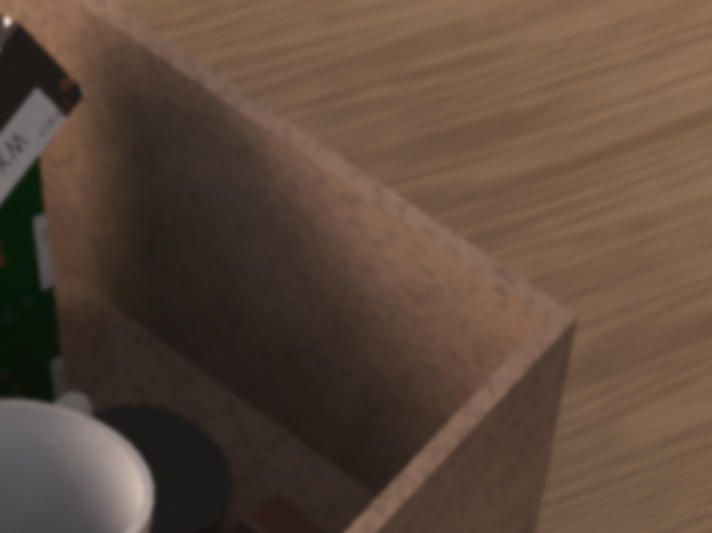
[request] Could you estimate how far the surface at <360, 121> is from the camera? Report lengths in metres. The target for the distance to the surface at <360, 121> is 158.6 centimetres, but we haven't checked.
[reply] The surface at <360, 121> sits about 1.006 m away.
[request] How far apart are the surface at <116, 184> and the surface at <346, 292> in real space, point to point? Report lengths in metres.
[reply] Close to 0.104 m.
